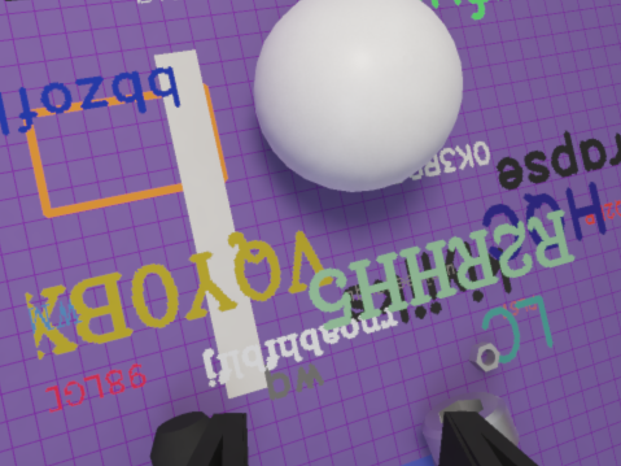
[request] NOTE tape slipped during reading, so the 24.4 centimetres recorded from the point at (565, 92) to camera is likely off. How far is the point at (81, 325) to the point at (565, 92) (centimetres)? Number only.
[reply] 21.9
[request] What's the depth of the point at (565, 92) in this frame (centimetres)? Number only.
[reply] 29.4
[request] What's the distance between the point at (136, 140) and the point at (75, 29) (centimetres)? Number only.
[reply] 4.3
